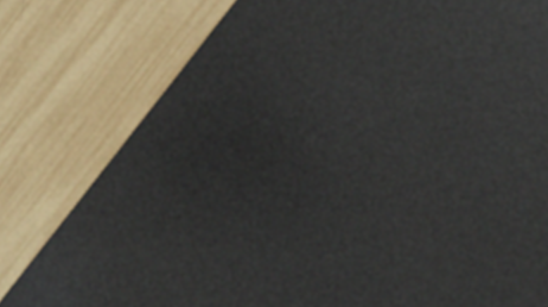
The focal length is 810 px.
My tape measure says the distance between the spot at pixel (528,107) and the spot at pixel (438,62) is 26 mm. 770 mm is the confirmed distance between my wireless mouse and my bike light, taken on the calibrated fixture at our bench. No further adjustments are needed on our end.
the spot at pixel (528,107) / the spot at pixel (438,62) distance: 26 mm.
